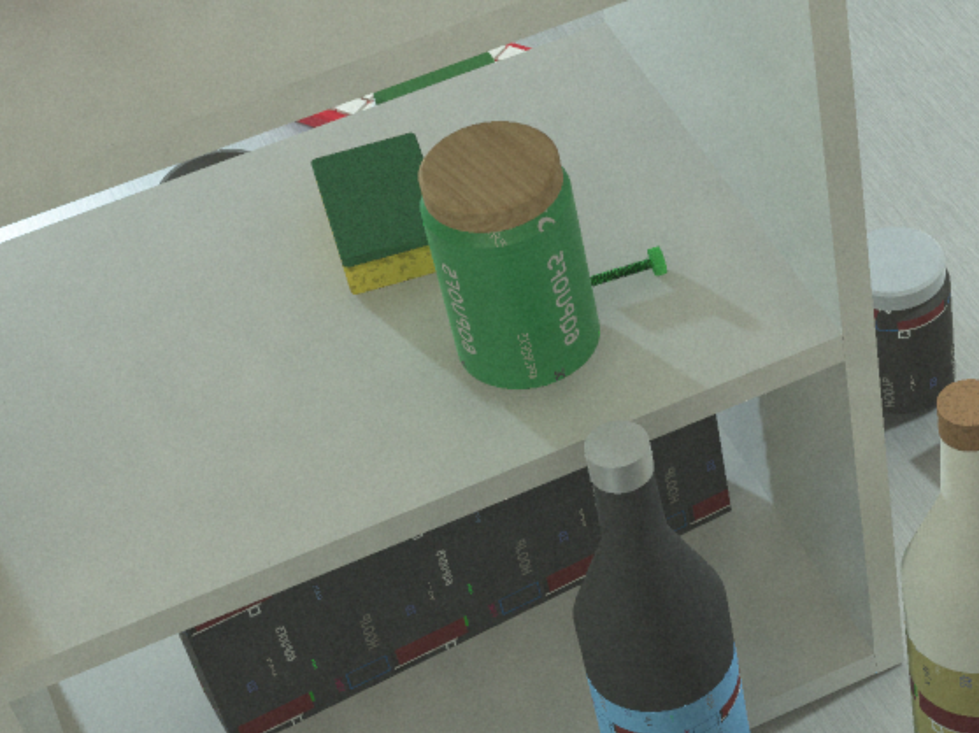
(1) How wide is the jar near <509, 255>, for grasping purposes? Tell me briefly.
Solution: Looks like 6.9 cm.
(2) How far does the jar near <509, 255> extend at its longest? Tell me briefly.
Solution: Roughly 12.8 cm at its longest.
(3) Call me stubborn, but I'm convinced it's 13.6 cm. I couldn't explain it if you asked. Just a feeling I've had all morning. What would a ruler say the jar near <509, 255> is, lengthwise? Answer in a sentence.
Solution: I'd put the jar near <509, 255> at 12.8 cm.
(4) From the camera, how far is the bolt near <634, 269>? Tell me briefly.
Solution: Maybe 125 cm.
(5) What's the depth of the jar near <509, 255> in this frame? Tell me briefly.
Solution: 114 cm.
